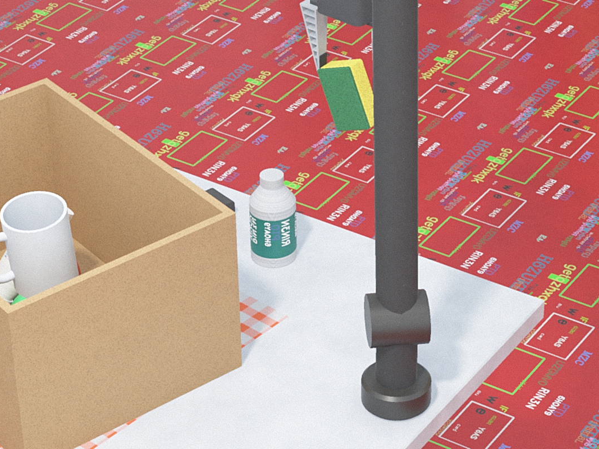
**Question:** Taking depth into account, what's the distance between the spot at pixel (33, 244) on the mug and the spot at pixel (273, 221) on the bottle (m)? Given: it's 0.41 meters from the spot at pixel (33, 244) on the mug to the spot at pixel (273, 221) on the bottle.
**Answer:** I'll go with the given 0.41 meters.

